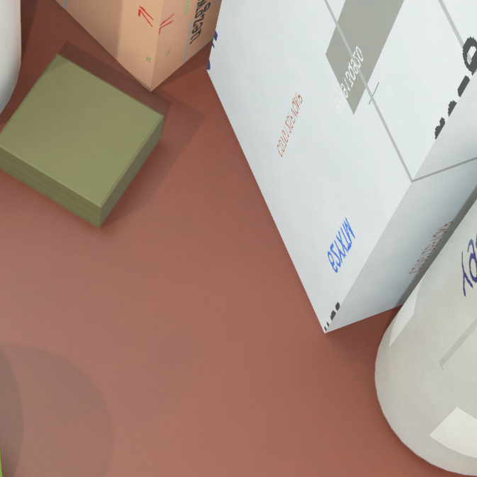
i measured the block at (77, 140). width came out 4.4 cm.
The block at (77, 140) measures 4.4 cm across.
